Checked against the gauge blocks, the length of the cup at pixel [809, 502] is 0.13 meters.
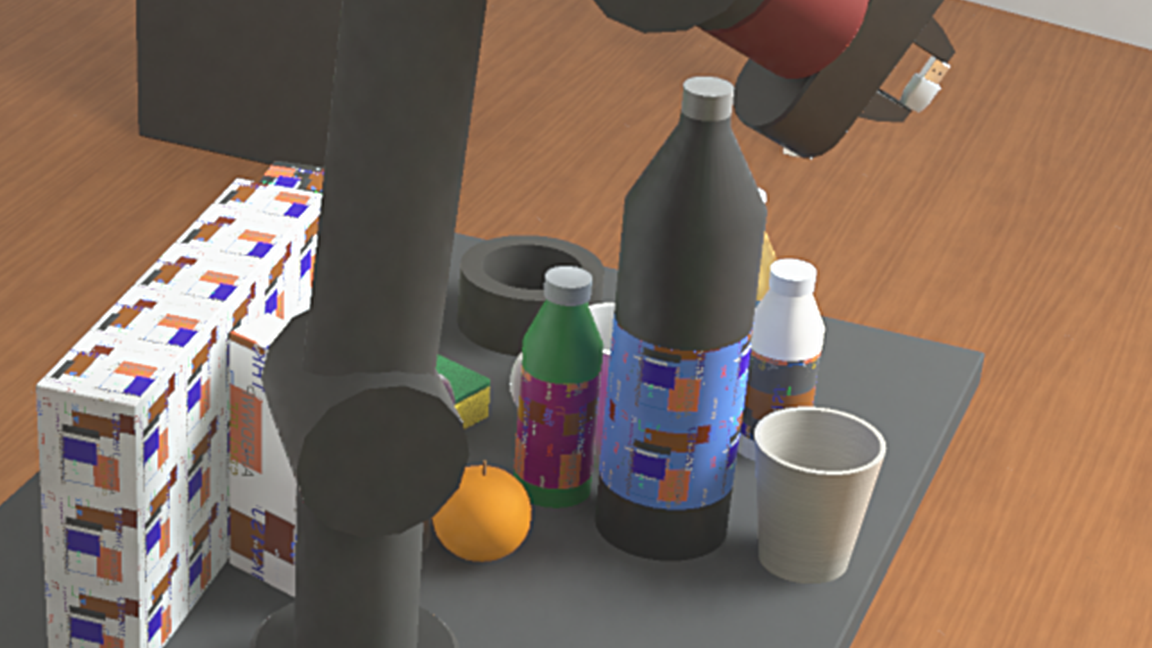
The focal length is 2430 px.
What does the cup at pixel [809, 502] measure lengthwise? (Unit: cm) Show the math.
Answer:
Physical span = 13.0 cm (from the question)
No estimate is needed, so the answer is 13.0 cm.
